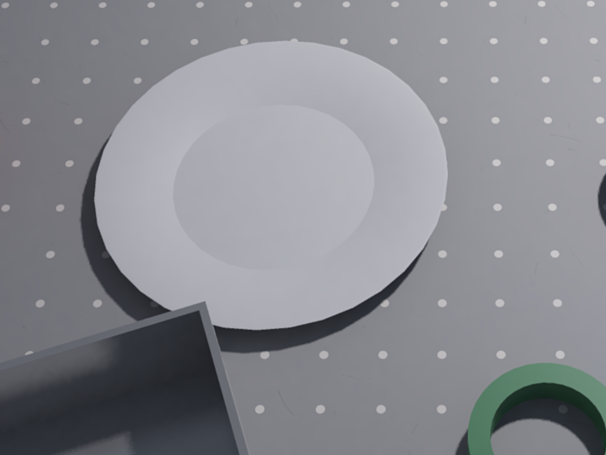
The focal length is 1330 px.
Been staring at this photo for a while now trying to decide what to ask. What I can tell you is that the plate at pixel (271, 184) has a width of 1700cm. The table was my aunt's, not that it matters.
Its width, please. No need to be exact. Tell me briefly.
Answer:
Roughly 26cm. The 1700cm figure must have the wrong number or unit.
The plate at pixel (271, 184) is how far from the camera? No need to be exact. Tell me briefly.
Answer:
That's 101cm.
